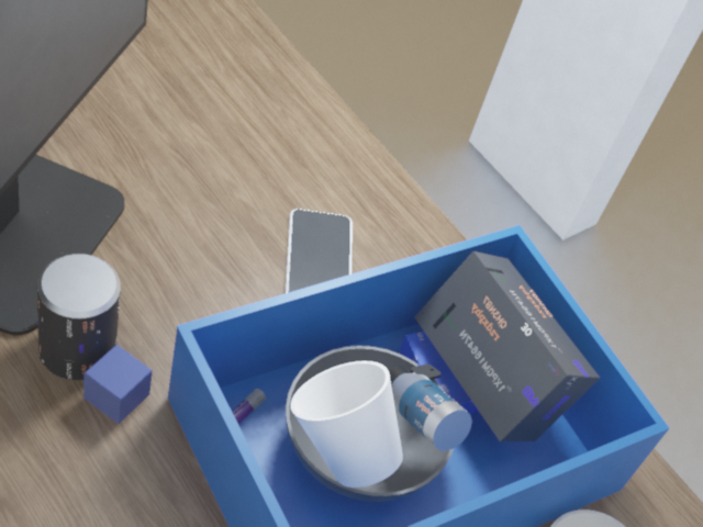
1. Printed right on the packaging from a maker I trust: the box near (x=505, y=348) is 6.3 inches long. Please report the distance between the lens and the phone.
about 45.8 inches
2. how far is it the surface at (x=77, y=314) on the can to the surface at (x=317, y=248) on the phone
about 11.7 inches
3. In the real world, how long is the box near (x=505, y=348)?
6.3 inches
